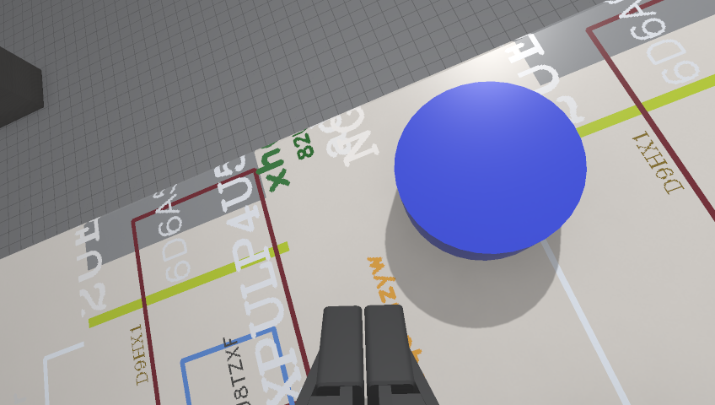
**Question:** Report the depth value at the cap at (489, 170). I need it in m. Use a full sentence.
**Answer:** The distance from the camera to the cap at (489, 170) is 0.106 meters.

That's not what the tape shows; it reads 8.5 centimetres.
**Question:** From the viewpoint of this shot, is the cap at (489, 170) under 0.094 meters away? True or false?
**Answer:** True

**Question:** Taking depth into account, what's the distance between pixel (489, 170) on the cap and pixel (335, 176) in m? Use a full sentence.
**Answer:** The vector from pixel (489, 170) on the cap to pixel (335, 176) has a length of 0.046 meters.

